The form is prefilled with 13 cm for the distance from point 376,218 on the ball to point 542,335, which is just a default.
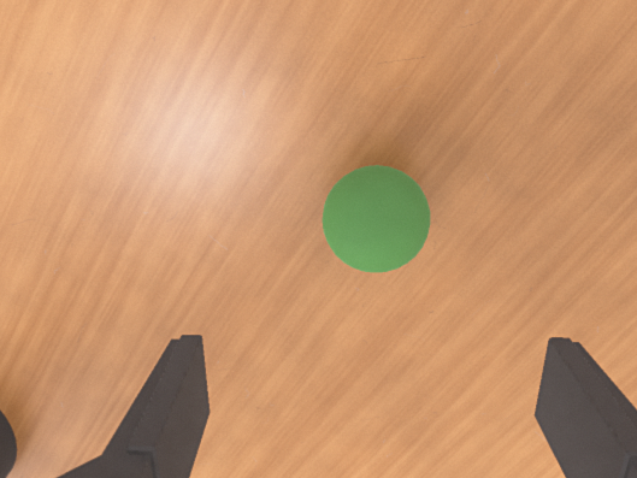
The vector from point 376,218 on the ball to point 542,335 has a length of 11.9 cm.
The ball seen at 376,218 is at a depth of 19.4 cm.
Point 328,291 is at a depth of 25.3 cm.
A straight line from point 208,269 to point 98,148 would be 7.1 cm long.
